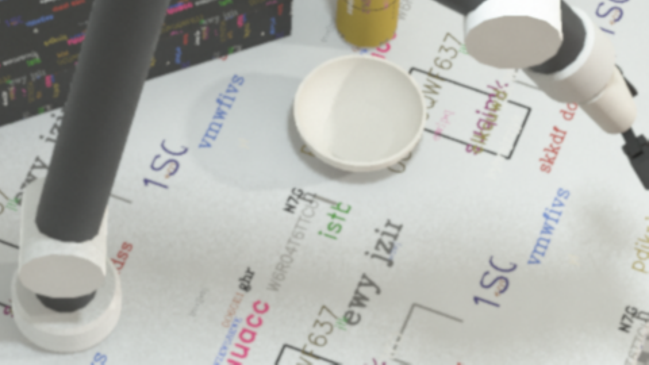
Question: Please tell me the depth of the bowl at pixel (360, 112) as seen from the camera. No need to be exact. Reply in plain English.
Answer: In camera coordinates, the bowl at pixel (360, 112) has a depth of 288 cm.

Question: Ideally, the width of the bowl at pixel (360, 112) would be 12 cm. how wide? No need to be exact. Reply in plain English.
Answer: The physical width of the bowl at pixel (360, 112) comes out to 11 cm.

